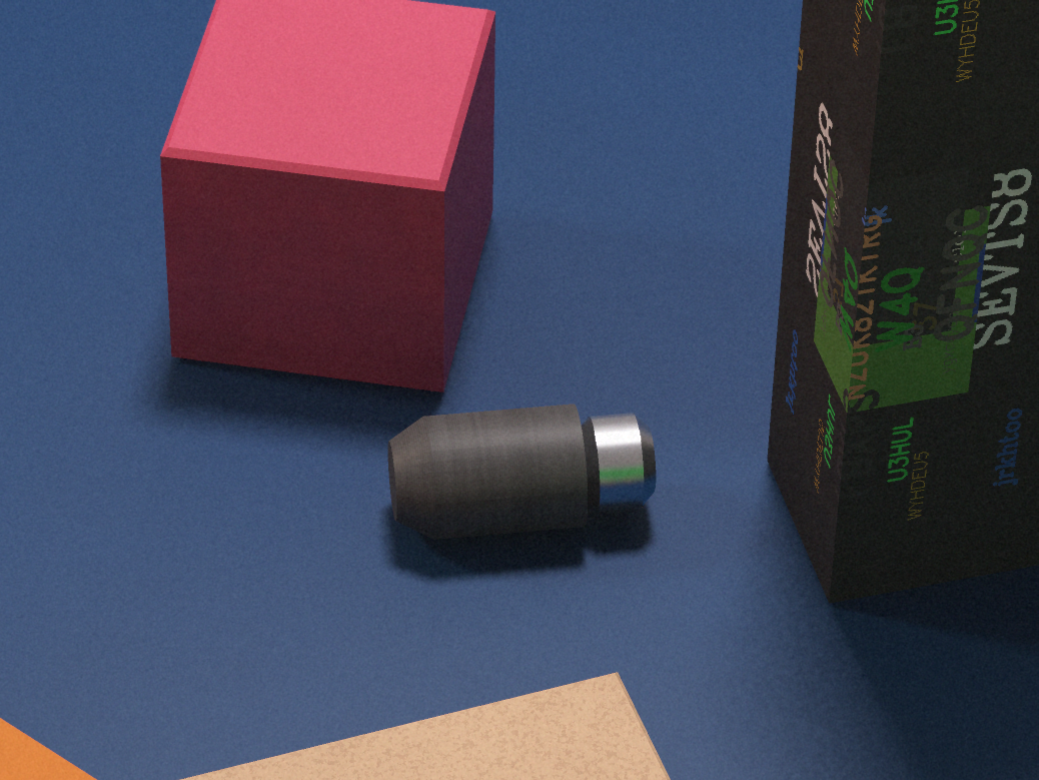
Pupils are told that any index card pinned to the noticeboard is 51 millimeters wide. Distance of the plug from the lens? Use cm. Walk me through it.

Actual size ≈ 2.3 cm
Edge pixels: (517, 409), (527, 531)
Apparent size = √((527 − 517)² + (531 − 409)²) = 122 px
Focal length ≈ 4280 px
Depth = focal length × actual size / apparent size = 4280 × 2.3 / 122 = 80.7 cm
